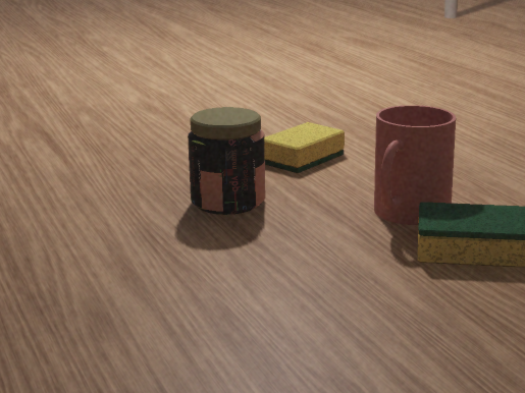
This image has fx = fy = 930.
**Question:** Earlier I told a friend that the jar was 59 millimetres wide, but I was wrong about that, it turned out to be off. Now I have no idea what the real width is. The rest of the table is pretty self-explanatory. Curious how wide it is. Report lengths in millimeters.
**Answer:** 76 millimetres.

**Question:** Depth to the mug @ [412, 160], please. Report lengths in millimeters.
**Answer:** 906 millimetres.

